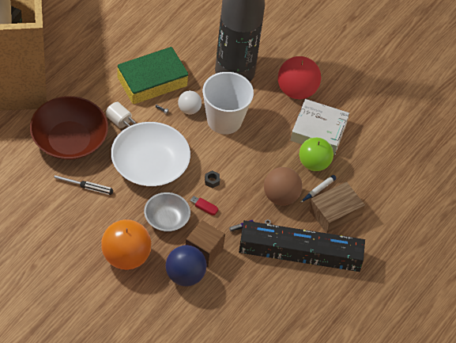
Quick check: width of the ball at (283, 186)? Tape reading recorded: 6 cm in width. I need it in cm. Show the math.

Actual size ~ 6.0 cm, as given
No estimate is needed, so the answer is 6.0 cm.
